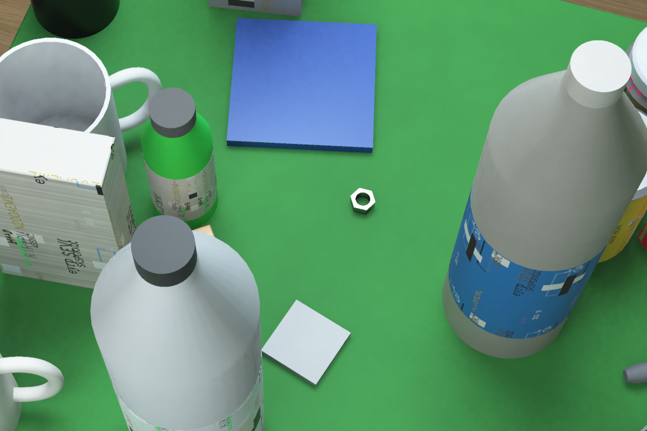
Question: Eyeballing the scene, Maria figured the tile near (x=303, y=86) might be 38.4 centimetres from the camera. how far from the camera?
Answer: about 100.4 centimetres

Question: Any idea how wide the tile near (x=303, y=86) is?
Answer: about 10.8 centimetres

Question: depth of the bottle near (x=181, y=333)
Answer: about 64.9 centimetres

